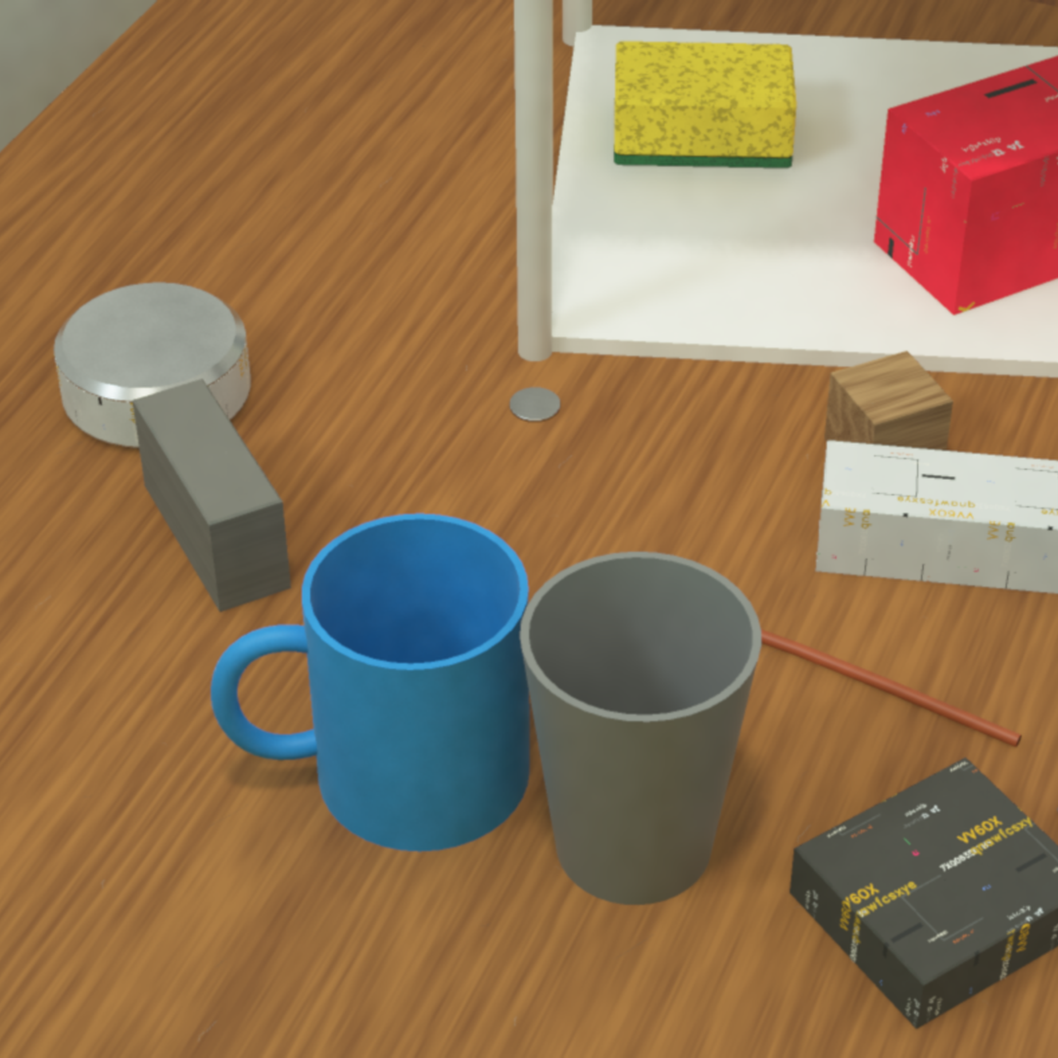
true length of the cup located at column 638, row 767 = 128 mm
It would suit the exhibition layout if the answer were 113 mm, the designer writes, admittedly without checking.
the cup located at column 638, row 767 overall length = 128 mm
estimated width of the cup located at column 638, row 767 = 74 mm
